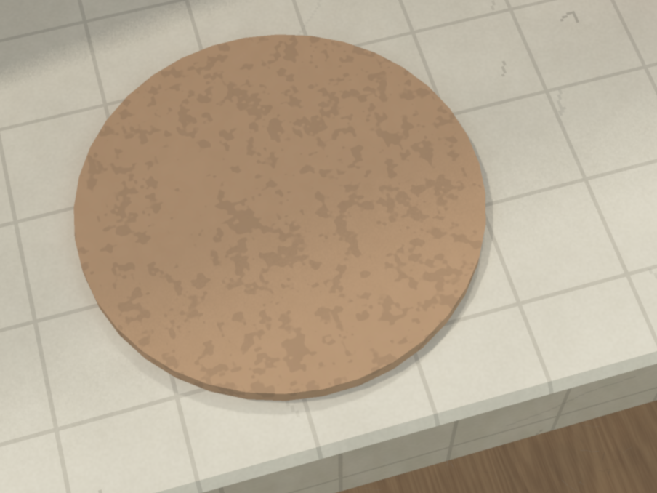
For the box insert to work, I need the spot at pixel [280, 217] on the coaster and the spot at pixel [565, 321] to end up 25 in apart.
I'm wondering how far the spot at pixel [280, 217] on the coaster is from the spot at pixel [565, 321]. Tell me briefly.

About 2.6 in.

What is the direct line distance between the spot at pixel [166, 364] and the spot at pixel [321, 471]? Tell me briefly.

~1.5 in

